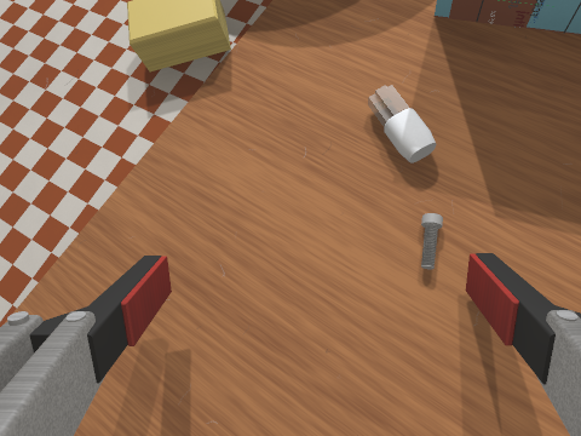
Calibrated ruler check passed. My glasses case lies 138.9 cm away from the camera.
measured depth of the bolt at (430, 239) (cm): 15.7
